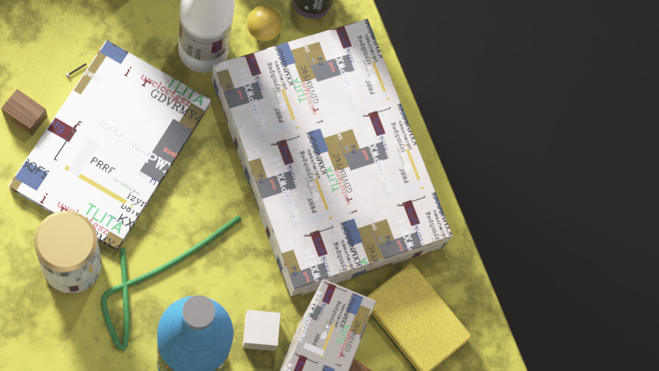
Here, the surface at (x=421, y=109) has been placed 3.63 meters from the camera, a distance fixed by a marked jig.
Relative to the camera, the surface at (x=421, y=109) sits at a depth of 3.63 meters.
